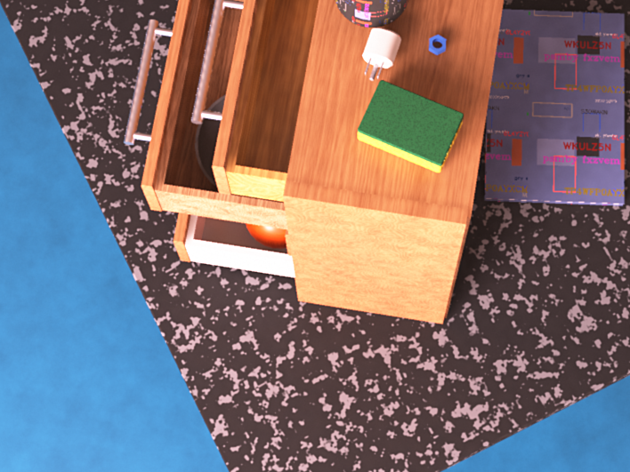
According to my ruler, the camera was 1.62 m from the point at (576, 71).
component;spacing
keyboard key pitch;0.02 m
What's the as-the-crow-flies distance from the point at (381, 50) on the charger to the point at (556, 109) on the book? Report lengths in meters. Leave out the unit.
0.4
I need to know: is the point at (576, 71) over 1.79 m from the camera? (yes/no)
No
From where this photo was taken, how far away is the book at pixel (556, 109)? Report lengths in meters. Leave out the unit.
1.61
